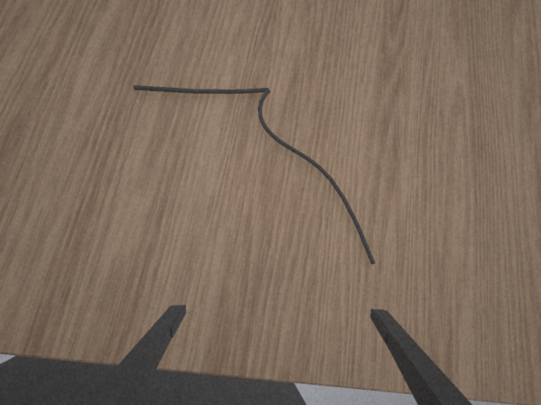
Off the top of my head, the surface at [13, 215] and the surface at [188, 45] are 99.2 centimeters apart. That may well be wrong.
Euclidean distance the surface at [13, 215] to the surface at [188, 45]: 18.7 centimeters
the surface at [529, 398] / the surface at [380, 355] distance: 15.1 centimeters
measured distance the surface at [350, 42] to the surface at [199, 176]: 21.1 centimeters
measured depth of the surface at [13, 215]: 16.8 centimeters
